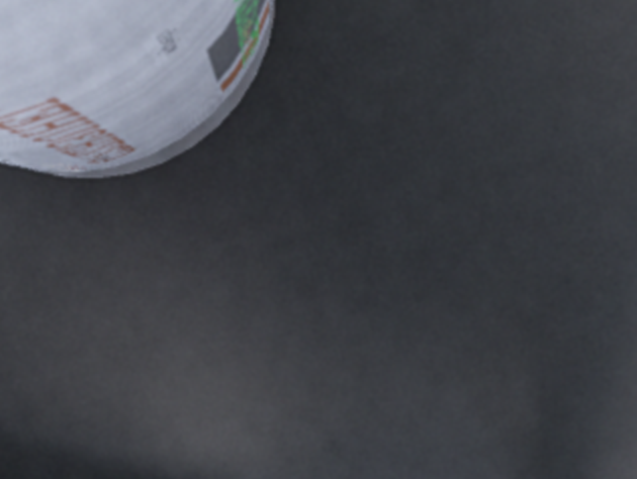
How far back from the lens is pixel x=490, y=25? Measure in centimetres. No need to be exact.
~14 centimeters
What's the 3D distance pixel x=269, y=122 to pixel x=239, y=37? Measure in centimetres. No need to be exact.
~4 centimeters
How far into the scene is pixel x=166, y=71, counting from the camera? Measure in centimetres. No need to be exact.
~8 centimeters
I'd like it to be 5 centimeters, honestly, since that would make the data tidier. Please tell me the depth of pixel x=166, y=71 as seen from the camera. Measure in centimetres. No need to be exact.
~8 centimeters
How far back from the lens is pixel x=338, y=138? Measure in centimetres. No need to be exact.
~13 centimeters
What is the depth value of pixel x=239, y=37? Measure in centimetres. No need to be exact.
~10 centimeters
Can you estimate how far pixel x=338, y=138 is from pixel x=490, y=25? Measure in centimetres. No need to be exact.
~3 centimeters
